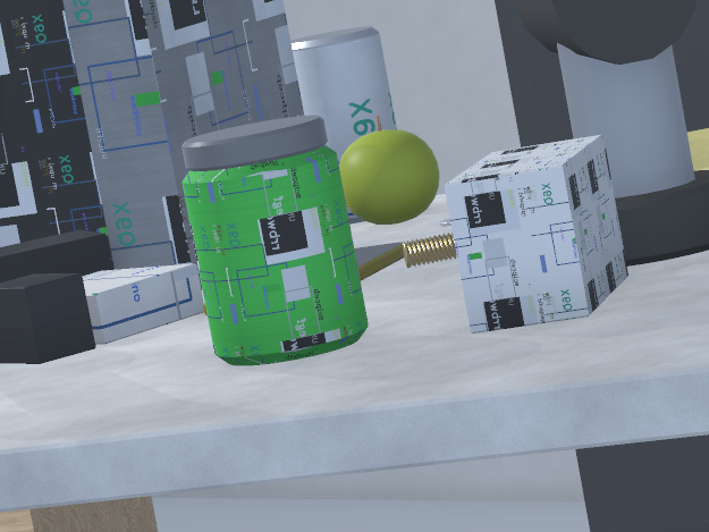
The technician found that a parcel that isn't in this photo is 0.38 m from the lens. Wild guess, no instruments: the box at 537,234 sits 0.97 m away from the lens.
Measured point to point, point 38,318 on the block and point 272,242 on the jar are 0.22 m apart.
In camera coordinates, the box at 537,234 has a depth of 1.92 m.
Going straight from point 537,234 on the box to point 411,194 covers 0.54 m.
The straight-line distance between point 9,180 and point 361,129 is 0.24 m.
